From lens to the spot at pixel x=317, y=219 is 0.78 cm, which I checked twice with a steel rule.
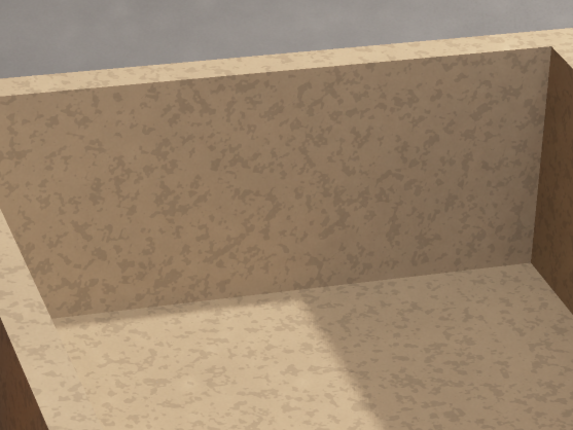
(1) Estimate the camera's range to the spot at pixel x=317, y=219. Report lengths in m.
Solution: That 0.78 cm doesn't fit this picture. I'd estimate 0.775 m.
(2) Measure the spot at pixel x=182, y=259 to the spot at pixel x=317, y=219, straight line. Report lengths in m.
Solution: About 0.042 m
